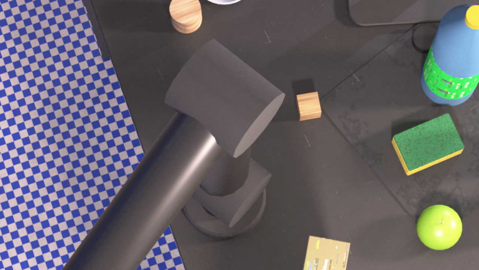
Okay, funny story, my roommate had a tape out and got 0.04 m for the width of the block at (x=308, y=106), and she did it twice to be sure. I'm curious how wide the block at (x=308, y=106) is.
0.04 m
